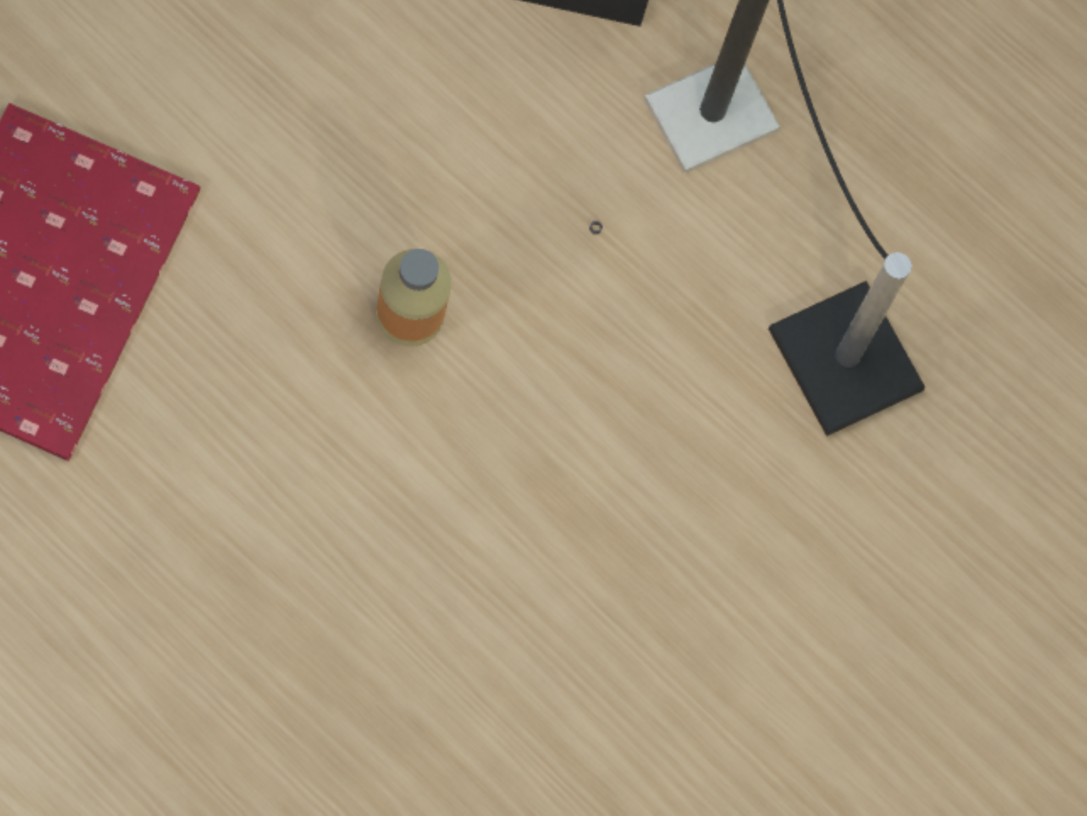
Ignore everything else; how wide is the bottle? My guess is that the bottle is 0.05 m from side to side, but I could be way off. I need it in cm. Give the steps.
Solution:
Distance from the camera ≈ 313.2 cm
Edges: (379, 290), (445, 303)
Size in the image = sqrt((445 - 379)^2 + (303 - 290)^2) = 67 px
Focal length ≈ 4050 px
Real size = distance from the camera * size in the image / focal length = 313.2 * 67 / 4050 = 5.2 cm
